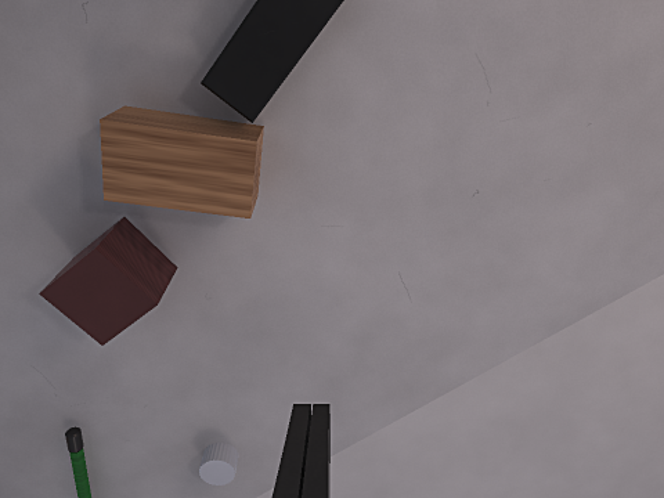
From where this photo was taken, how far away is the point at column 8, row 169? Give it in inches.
9.5
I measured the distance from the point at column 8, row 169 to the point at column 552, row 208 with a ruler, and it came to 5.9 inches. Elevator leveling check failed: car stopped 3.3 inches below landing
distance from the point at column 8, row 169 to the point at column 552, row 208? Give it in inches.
5.9
